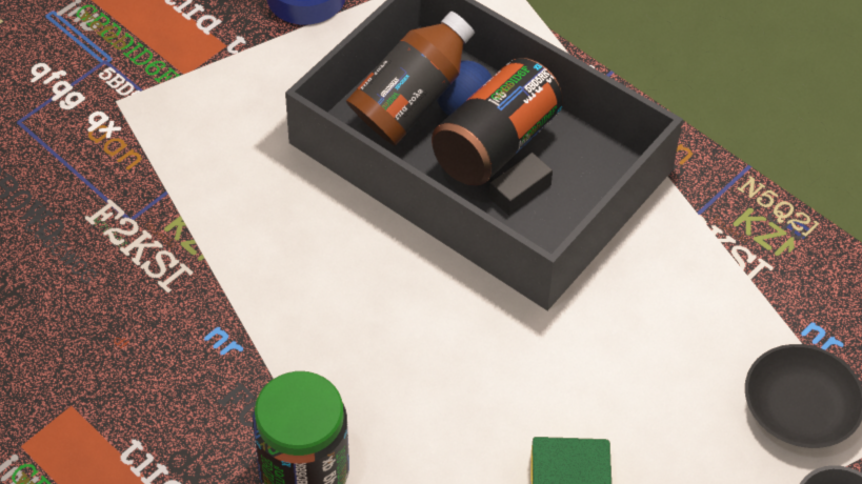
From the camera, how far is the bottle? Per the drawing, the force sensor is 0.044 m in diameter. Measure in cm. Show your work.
Actual size ≈ 6.0 cm
Edge pixels: (391, 50), (440, 95)
Apparent size = √((440 - 391)² + (95 - 50)²) = 67 px
Focal length ≈ 1780 px
Depth = focal length × actual size / apparent size = 1780 × 6.0 / 67 = 159.4 cm
